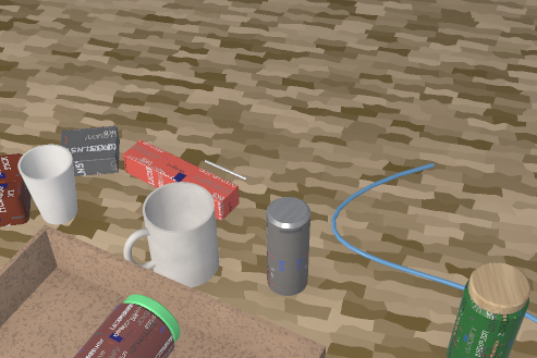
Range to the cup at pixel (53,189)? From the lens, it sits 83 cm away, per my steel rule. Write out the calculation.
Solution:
Distance = 83.0 cm (given)
There's nothing to calculate: the depth is 83.0 cm.
